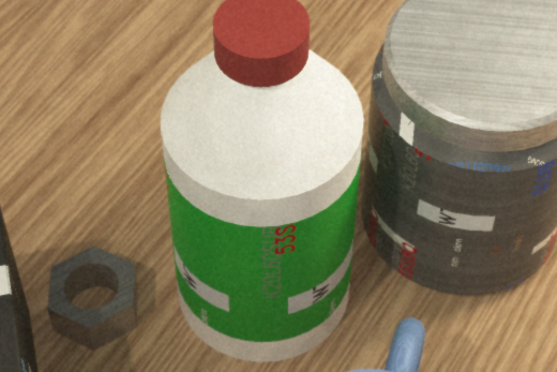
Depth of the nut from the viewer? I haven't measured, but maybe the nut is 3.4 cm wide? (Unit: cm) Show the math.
True size ≈ 3.3 cm
Opposite edges: (49, 296), (136, 299)
Size in the image = √((136 - 49)² + (299 - 296)²) = 87 px
Focal length ≈ 1270 px
Depth = focal length × true size / size in the image = 1270 × 3.3 / 87 = 48.2 cm
